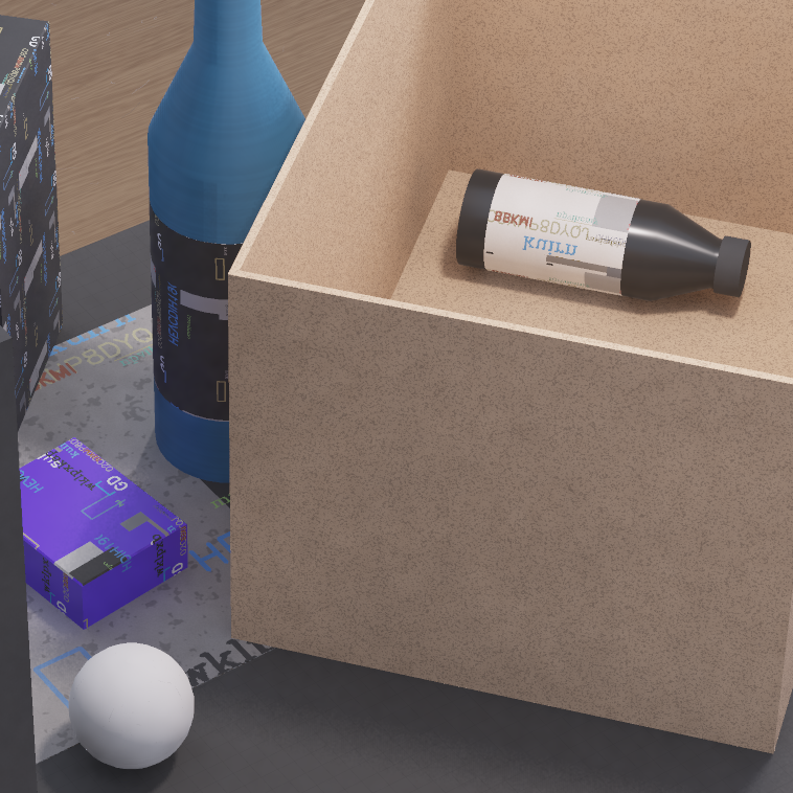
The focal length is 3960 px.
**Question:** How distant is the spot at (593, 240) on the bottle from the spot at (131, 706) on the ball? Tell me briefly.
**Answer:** About 0.41 meters, straight-line.

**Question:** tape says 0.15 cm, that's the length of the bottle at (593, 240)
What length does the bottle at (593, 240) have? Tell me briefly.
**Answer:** 0.15 cm can't be right. It looks like about 0.15 meters.

